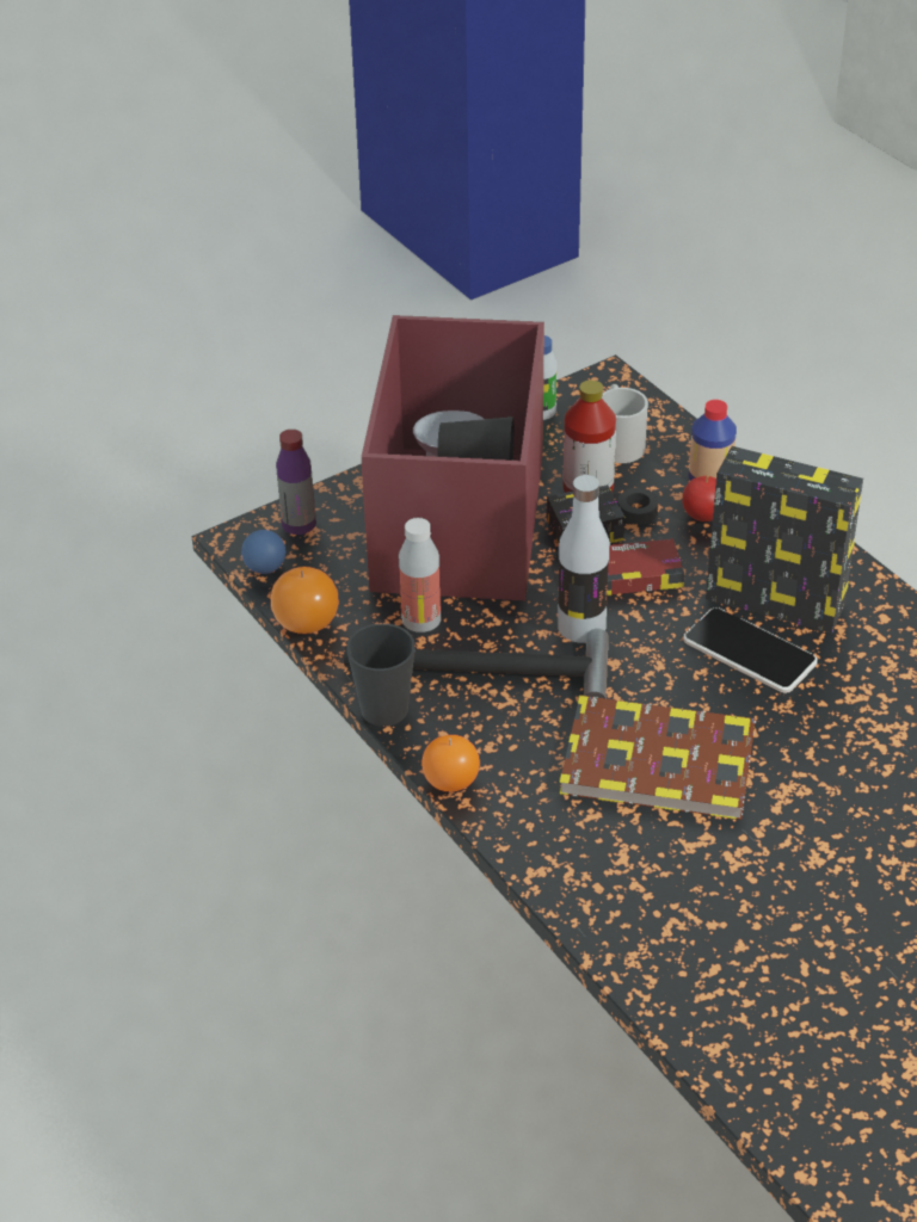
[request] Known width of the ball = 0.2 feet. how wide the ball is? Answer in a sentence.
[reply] The ball has a width of 0.2 feet.
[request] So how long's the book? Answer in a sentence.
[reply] The longest visible dimension of the book is 0.8 feet.
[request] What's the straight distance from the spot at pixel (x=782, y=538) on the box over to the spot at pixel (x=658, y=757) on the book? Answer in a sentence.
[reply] The segment joining the spot at pixel (x=782, y=538) on the box and the spot at pixel (x=658, y=757) on the book has a length of 1.2 feet.
